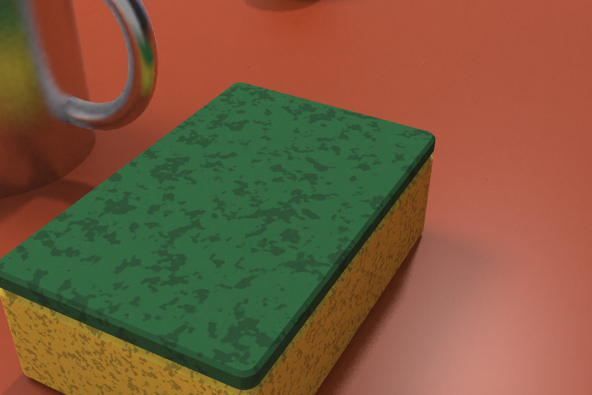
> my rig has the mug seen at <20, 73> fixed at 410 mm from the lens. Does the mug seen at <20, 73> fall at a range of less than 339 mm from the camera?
No
